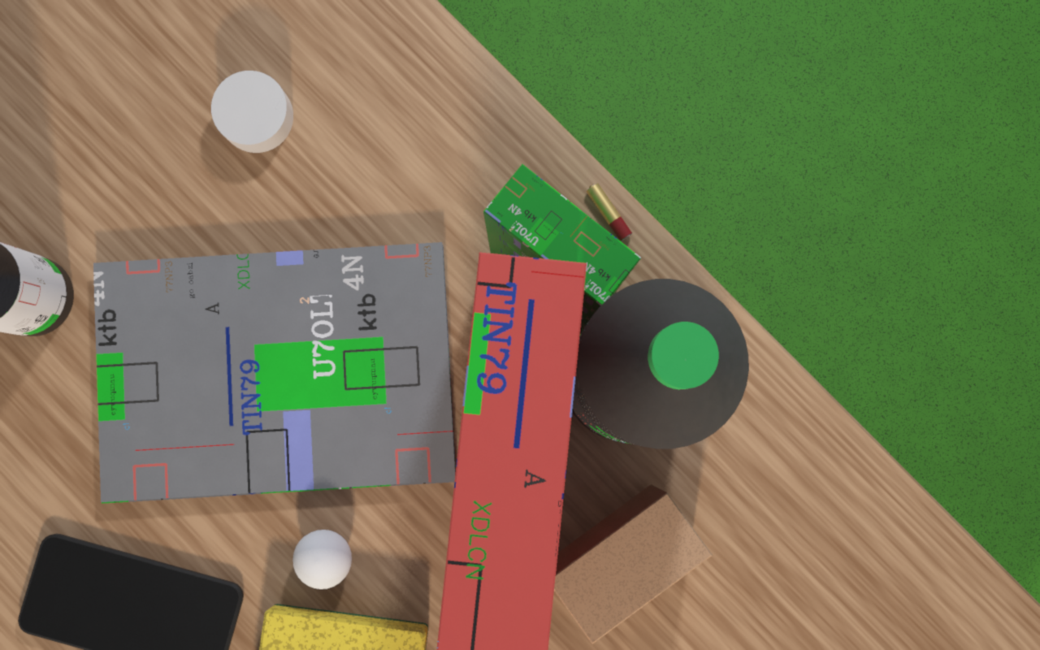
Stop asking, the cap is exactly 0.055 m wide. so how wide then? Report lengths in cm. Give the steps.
Real size = 5.5 cm (your figure)
There's nothing to calculate: the width is 5.5 cm.
